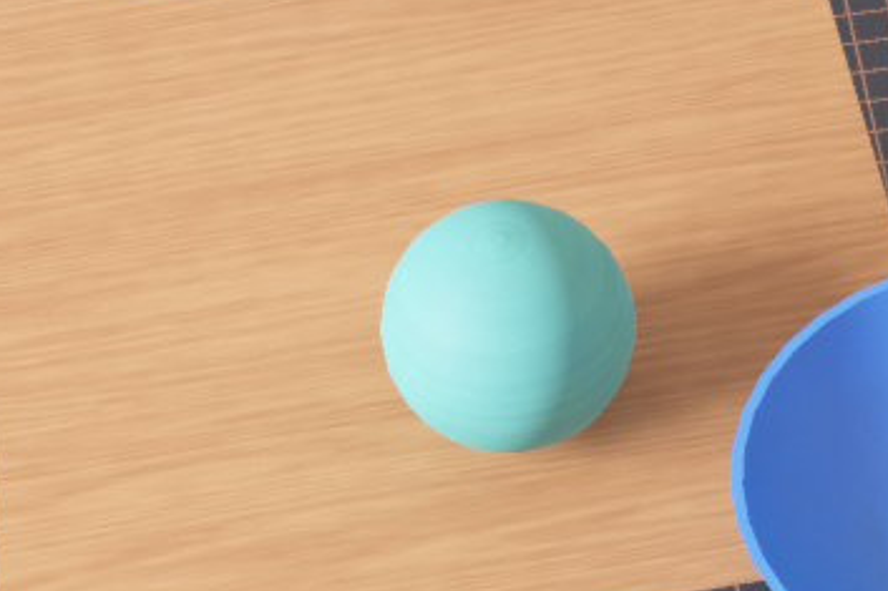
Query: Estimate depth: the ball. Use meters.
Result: 0.924 m
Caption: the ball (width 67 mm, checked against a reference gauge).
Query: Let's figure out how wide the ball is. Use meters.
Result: 0.067 m
